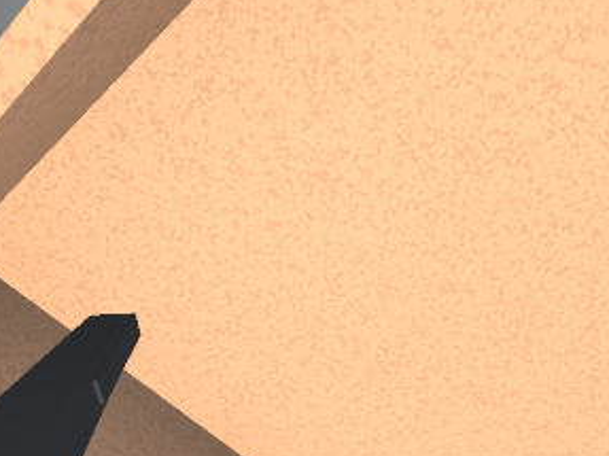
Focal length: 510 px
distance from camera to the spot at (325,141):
109 mm
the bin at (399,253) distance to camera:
121 mm
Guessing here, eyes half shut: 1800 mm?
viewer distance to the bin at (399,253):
121 mm
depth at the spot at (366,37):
99 mm
